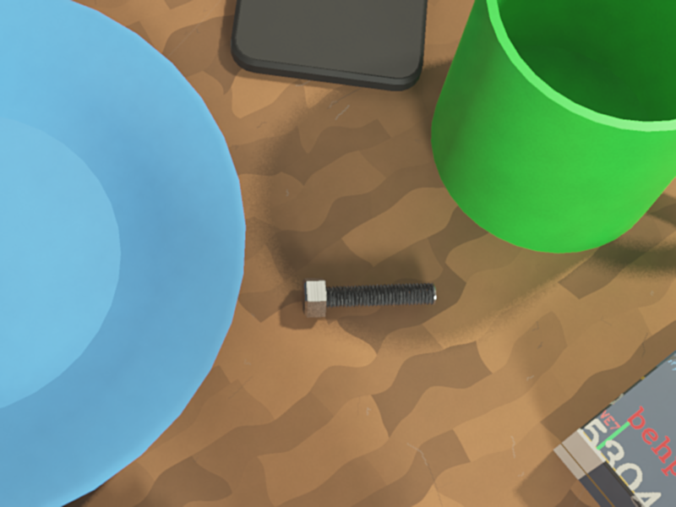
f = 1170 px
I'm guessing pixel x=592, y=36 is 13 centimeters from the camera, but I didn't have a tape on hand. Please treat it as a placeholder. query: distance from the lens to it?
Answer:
around 44.3 centimeters
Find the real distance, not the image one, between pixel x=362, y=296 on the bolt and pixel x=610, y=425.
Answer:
around 9.3 centimeters
